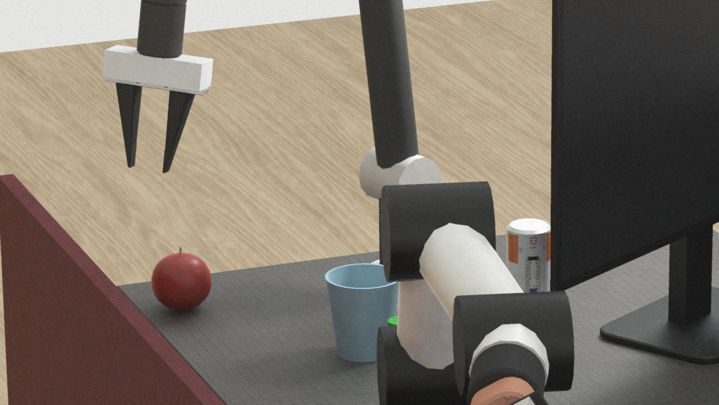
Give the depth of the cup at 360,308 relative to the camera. Estimated at 3.8 m.
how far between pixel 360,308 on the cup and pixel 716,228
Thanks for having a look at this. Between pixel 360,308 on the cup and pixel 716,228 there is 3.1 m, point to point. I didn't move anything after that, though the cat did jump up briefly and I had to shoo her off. 3.1 m
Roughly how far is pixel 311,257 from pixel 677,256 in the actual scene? 2.8 m
